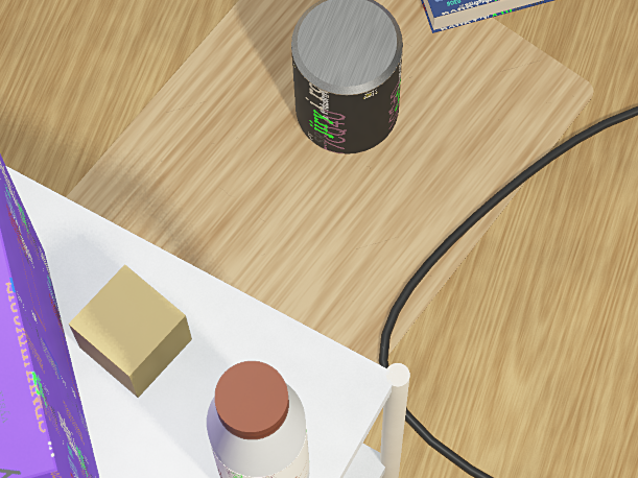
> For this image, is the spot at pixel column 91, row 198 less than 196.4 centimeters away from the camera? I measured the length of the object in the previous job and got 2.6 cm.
yes
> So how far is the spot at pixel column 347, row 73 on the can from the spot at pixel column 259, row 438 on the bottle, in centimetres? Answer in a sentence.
I get 50 centimeters.
